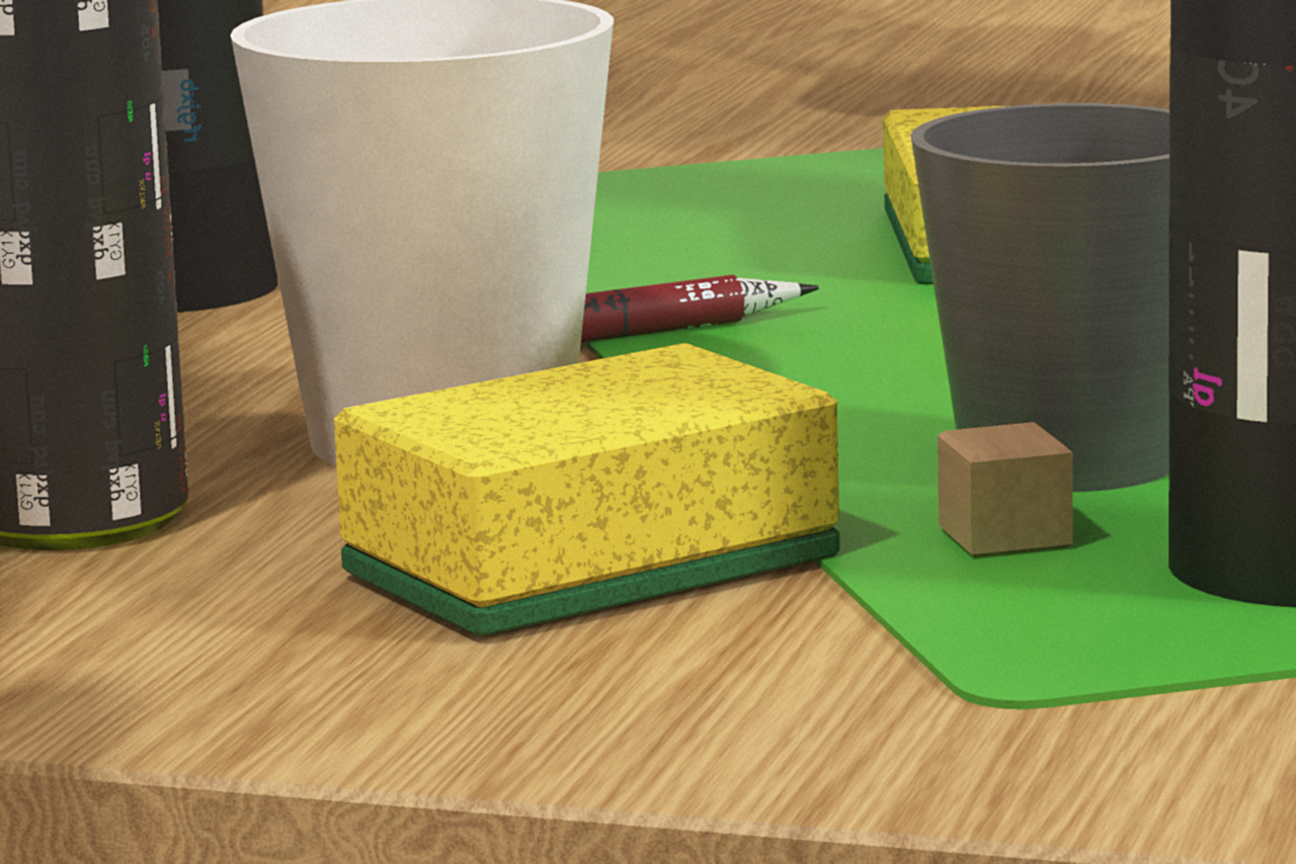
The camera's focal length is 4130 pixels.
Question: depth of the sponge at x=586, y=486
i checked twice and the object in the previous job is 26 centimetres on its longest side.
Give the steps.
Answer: Physical size ≈ 11.1 cm
Opposite edges: (340, 536), (837, 441)
Size in the image = sqrt((837 - 340)^2 + (536 - 441)^2) = 506 px
Distance from the camera = focal length * physical size / size in the image = 4130 * 11.1 / 506 = 90.6 cm
